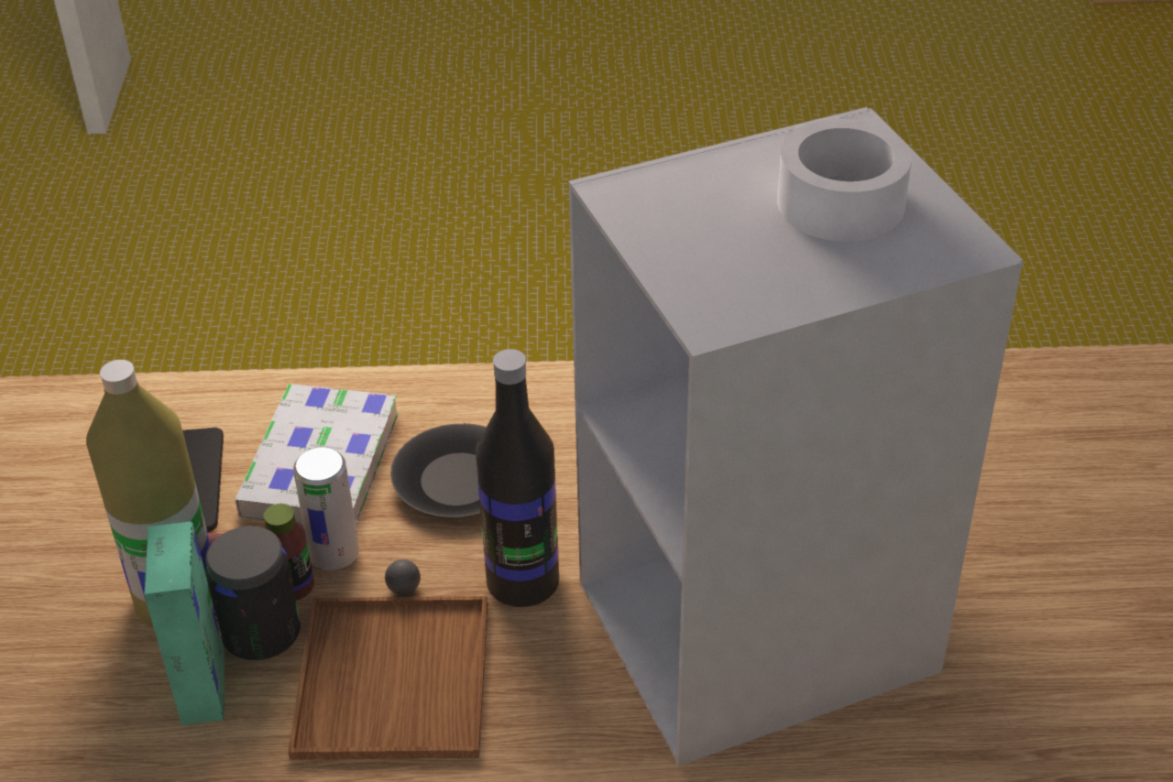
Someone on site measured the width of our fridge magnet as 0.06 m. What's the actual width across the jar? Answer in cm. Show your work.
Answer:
Distance ≈ 162.6 cm
Edge pixels: (213, 601), (293, 585)
Apparent size = √((293 - 213)² + (601 - 585)²) = 82 px
Focal length ≈ 1690 px
Real size = distance × apparent size / focal length = 162.6 × 82 / 1690 = 7.9 cm
